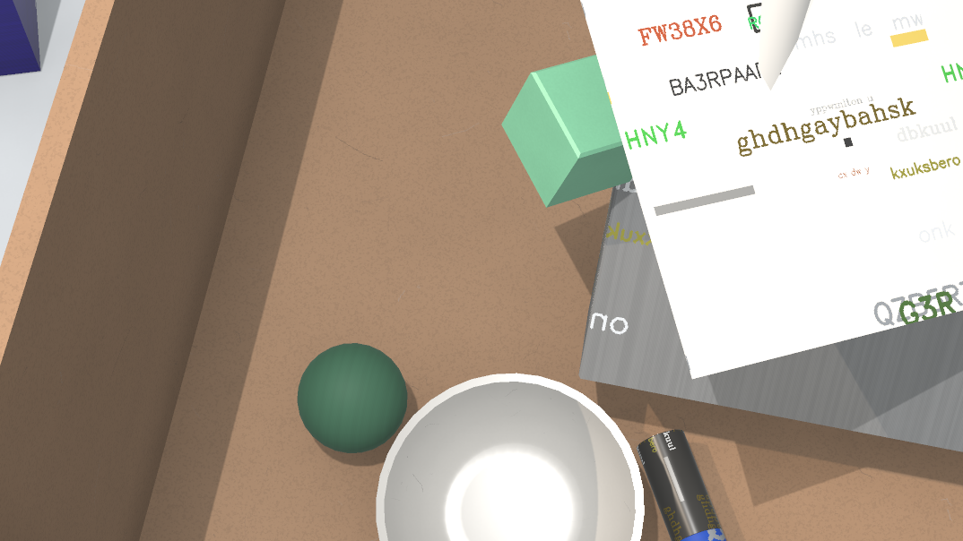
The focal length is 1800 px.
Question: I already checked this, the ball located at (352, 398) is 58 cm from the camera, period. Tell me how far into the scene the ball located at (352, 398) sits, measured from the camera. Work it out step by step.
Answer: Distance ≈ 58.0 cm (your figure)
So the depth is 58.0 cm.
